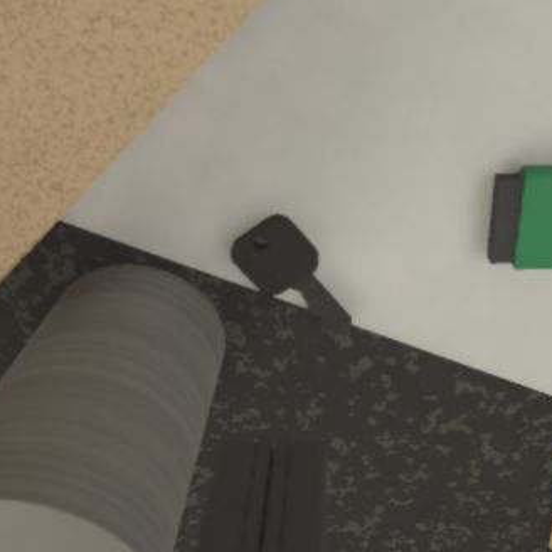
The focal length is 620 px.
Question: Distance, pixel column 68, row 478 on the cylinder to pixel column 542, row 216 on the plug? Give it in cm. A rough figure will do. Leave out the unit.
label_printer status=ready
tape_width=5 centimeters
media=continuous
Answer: 13

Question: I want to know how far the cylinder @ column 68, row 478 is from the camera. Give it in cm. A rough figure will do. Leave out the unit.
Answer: 12

